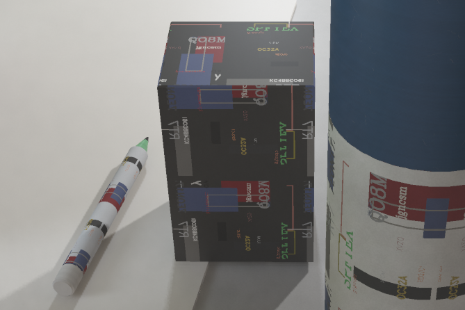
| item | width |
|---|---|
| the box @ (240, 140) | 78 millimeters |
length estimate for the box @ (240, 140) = 135 millimeters
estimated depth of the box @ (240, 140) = 513 millimeters
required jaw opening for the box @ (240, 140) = 78 millimeters
